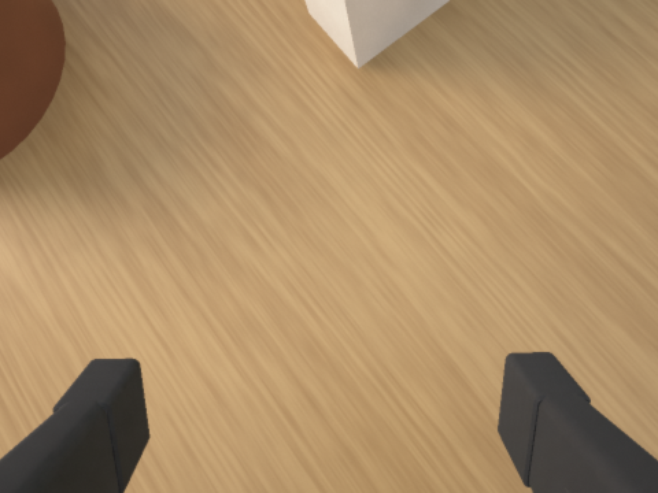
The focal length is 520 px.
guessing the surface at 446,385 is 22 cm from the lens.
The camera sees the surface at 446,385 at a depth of 17 cm.
